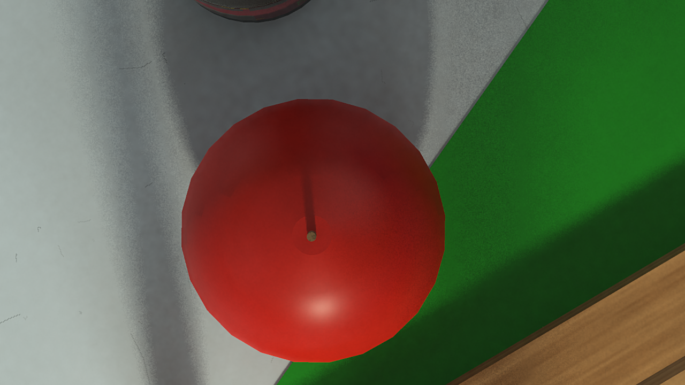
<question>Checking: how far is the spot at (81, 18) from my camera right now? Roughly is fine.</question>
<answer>That's 71 centimetres.</answer>
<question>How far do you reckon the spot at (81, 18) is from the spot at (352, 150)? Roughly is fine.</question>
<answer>The distance is about 11 centimetres.</answer>
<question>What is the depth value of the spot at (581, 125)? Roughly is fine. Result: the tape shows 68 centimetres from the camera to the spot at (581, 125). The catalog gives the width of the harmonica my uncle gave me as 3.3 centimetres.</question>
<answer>It's 68 centimetres, as stated.</answer>
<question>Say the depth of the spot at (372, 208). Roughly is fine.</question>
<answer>62 centimetres from the camera.</answer>
